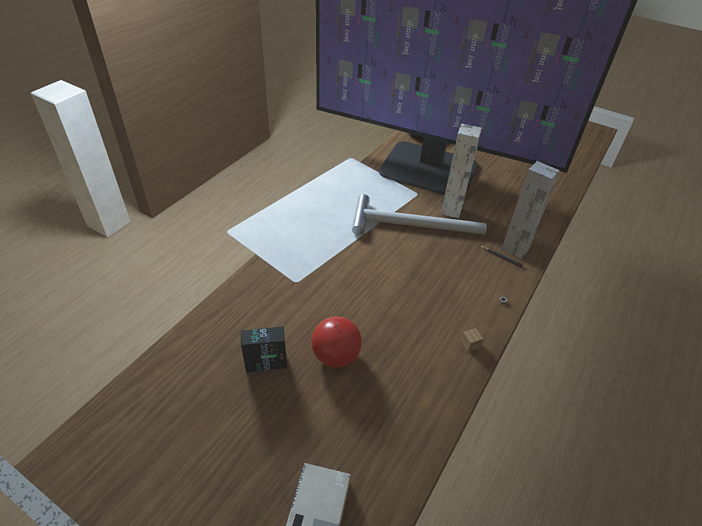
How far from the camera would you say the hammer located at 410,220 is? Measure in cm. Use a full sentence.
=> Measured from the camera, the hammer located at 410,220 is 111.3 cm away.
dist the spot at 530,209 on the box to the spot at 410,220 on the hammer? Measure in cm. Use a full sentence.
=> From the spot at 530,209 on the box to the spot at 410,220 on the hammer it is 25 cm.
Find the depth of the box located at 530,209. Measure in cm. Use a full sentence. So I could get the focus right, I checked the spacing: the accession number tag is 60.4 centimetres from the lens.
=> Relative to the camera, the box located at 530,209 sits at a depth of 99 cm.
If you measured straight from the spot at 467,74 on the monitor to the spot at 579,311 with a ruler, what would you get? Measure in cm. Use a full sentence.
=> The spot at 467,74 on the monitor and the spot at 579,311 are 123.7 cm apart.
